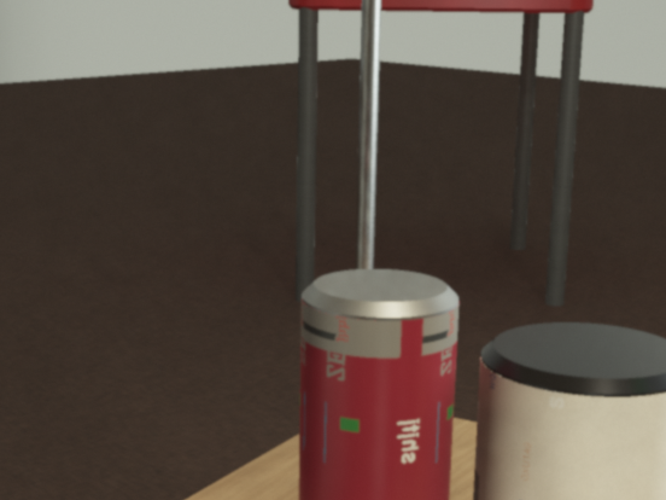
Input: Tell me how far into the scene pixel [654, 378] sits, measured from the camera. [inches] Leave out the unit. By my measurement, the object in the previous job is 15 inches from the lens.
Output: 16.9
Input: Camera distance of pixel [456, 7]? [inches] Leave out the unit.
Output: 74.2
